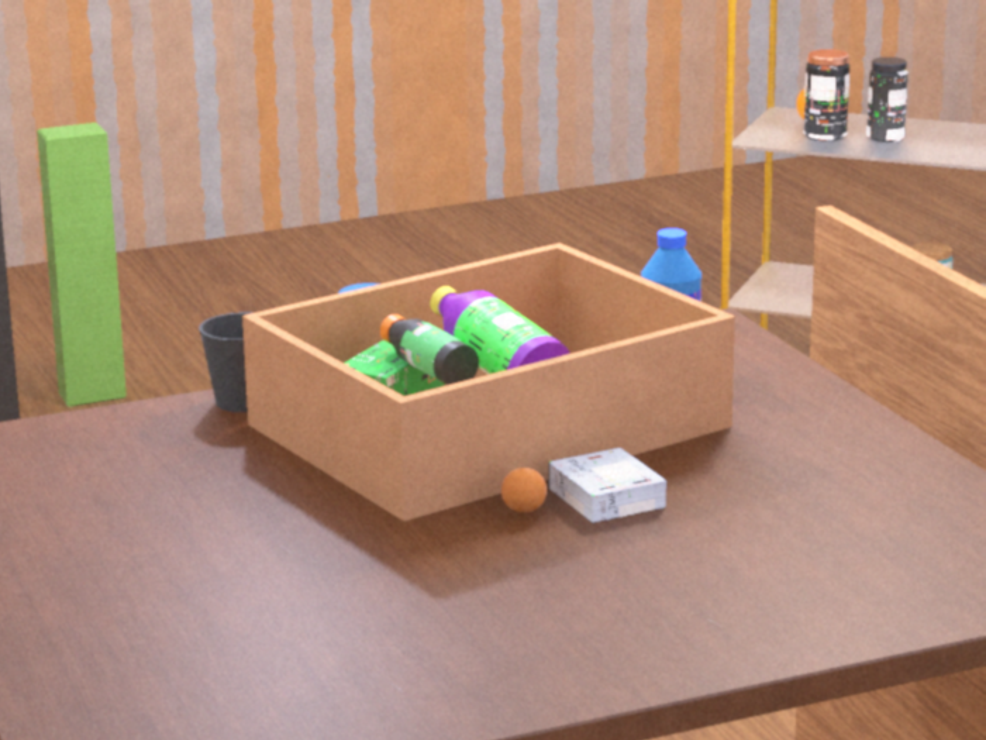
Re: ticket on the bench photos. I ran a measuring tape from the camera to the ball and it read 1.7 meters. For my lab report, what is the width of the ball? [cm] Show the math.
Depth: about 170.0 cm (as stated)
Edge pixels: (502, 490), (545, 490)
Span in pixels = 545 - 502 = 43 px
Focal length: about 2460 px
Physical span = depth * span in pixels / focal length = 170.0 * 43 / 2460 = 3.0 cm
